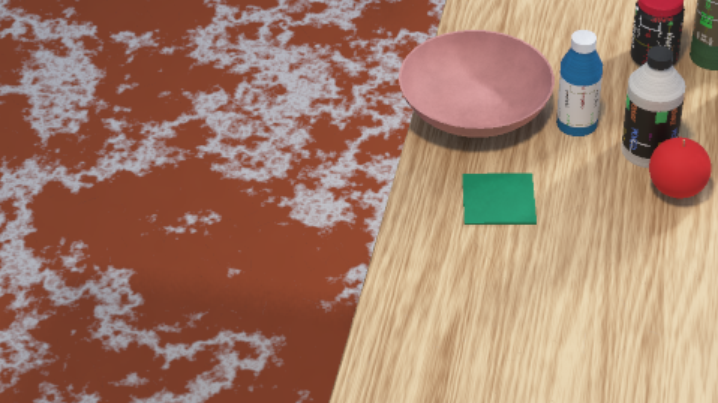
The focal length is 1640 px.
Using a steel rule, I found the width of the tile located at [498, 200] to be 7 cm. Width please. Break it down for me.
True span = 7.0 cm, as given
So the width is 7.0 cm.
